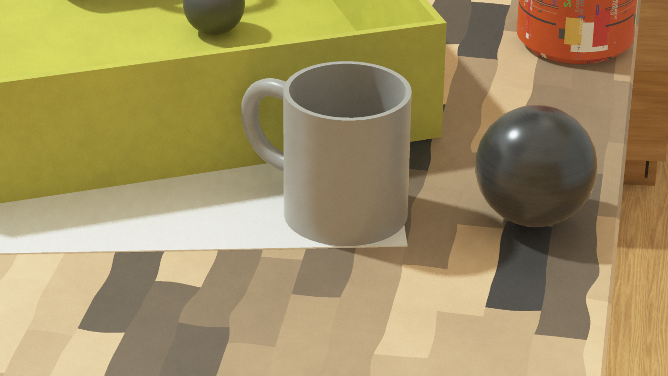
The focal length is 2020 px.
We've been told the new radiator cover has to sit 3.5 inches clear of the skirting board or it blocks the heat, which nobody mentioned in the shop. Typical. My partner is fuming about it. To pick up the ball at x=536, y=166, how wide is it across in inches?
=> Approximately 2.6 inches.
